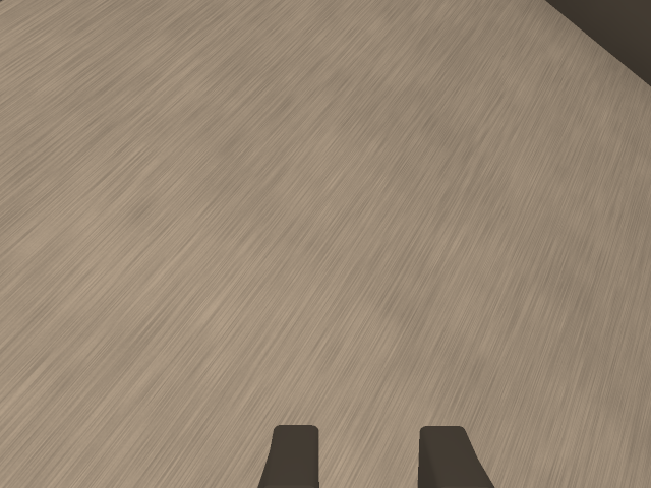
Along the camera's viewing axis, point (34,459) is 0.21 meters out.
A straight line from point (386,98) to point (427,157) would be 0.04 meters long.
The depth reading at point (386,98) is 0.34 meters.
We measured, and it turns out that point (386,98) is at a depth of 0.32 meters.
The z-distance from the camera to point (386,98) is 0.32 meters.
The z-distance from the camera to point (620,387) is 0.3 meters.
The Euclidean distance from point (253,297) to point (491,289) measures 0.13 meters.
